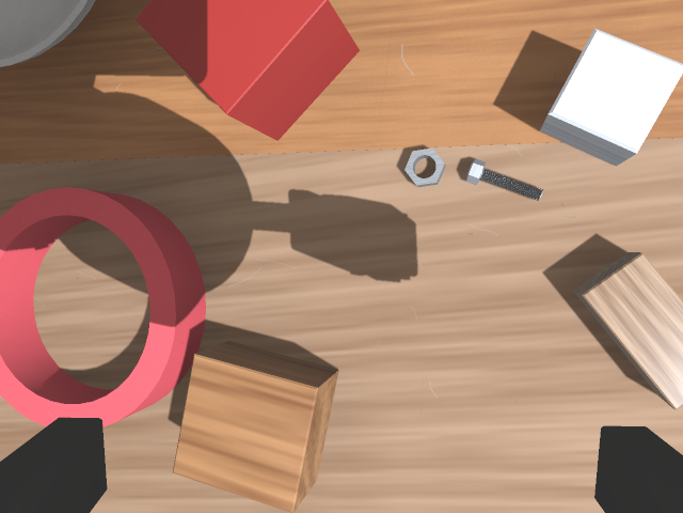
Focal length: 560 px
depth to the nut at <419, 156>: 20.8 cm
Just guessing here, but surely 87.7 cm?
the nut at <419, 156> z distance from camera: 20.8 cm
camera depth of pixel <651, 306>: 17.9 cm
